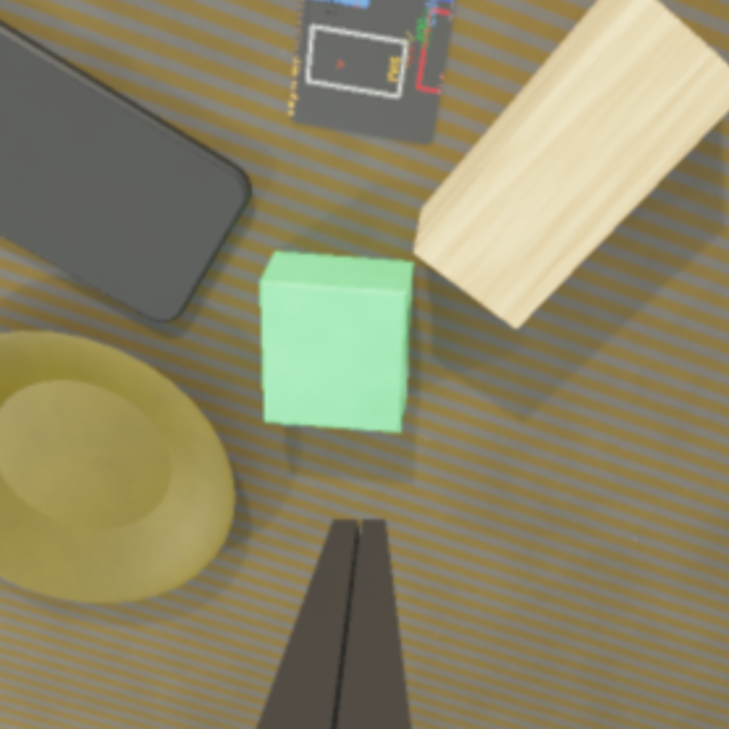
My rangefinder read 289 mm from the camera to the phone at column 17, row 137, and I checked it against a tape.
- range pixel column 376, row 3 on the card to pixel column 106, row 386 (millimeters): 162
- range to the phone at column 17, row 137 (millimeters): 289
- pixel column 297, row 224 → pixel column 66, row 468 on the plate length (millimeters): 134
